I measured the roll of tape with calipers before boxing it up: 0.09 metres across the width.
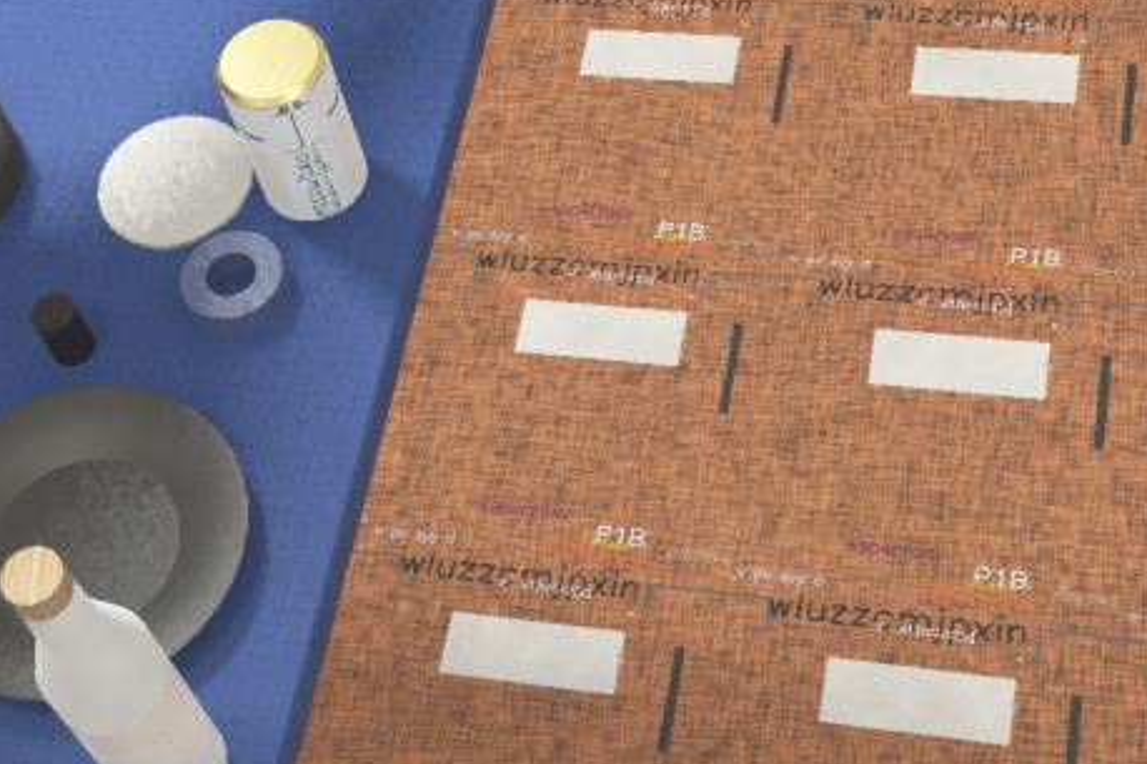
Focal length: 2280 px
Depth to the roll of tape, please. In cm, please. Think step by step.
Physical span = 9.0 cm (given)
Opposite edges: (188, 306), (282, 259)
Span in the image = sqrt((282 - 188)**2 + (306 - 259)**2) = 105 px
Distance = focal length * physical span / span in the image = 2280 * 9.0 / 105 = 195.4 cm
